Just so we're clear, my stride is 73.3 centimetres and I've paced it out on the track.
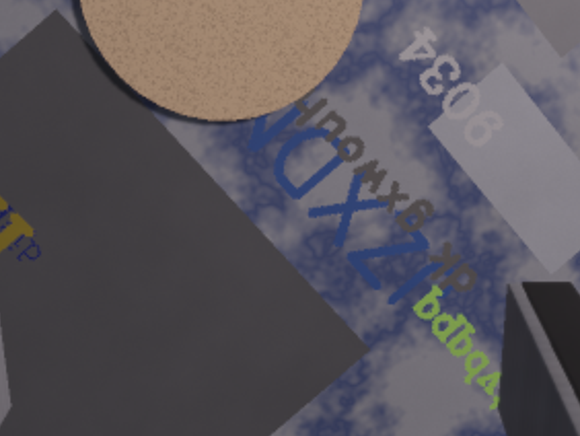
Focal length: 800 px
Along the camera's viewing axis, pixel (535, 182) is 28.5 centimetres out.
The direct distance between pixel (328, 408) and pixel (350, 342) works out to 2.6 centimetres.
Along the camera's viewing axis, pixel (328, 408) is 30.2 centimetres out.
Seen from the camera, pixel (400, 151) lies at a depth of 27.7 centimetres.
